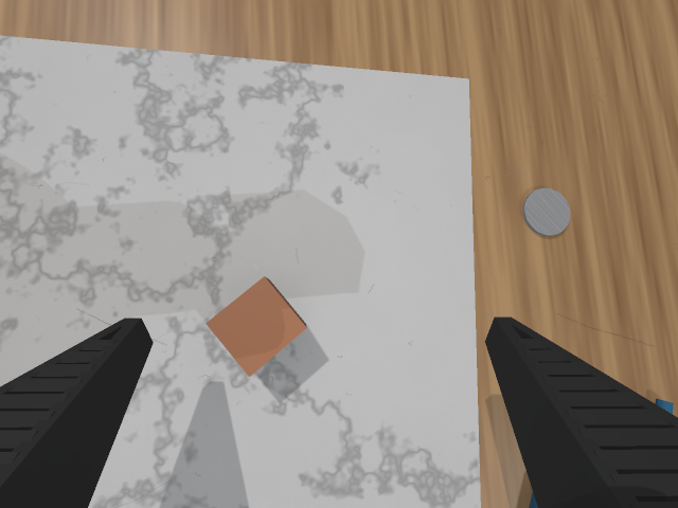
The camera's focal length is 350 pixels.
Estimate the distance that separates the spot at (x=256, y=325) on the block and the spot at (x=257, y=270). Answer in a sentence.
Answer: That's roughly 2.9 cm.
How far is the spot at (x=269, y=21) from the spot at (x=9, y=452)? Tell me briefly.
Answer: Estimated: 16.9 cm.
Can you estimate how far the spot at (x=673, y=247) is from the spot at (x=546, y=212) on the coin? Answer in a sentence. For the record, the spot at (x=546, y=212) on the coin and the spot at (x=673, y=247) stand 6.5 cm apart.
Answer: I get 6.5 cm.
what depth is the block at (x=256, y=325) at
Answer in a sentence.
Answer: It's 11.7 cm away.
